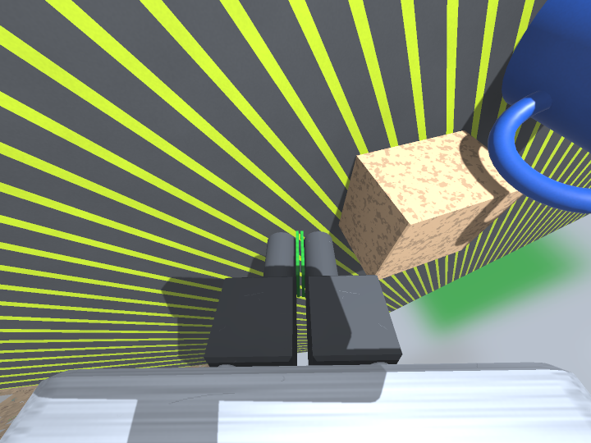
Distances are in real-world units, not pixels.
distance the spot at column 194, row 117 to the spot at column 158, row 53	2 cm
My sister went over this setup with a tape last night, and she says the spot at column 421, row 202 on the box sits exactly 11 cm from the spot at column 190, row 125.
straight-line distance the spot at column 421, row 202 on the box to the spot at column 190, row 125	11 cm
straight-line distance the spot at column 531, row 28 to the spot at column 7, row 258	27 cm
